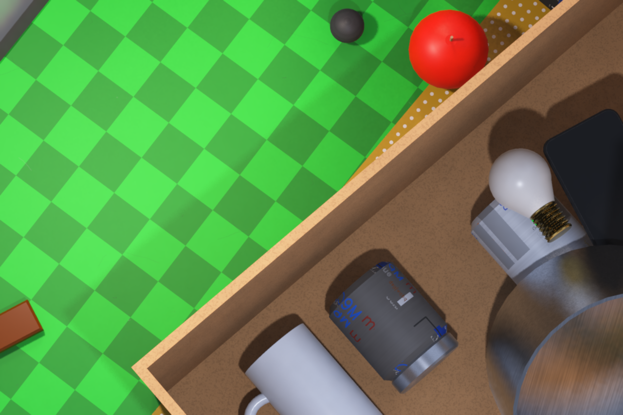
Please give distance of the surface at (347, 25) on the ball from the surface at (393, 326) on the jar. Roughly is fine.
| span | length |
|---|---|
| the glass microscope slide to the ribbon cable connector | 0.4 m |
0.3 m
